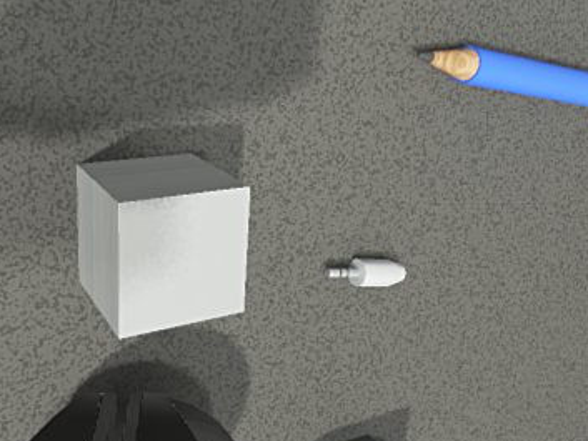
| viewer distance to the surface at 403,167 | 26.6 cm |
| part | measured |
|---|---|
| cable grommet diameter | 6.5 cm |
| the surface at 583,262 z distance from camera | 35.7 cm |
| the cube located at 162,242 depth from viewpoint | 17.2 cm |
